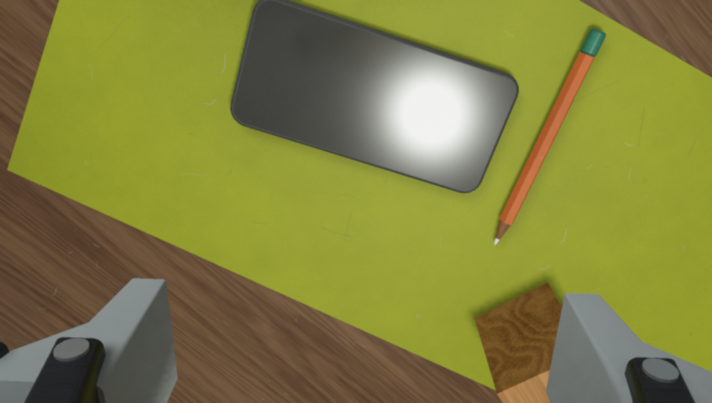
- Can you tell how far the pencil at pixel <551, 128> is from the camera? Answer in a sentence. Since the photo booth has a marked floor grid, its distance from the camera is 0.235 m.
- Measured from the camera, the pencil at pixel <551, 128> is 0.235 m away.
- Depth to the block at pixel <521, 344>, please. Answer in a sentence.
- The camera is separated from the block at pixel <521, 344> by 0.242 m.
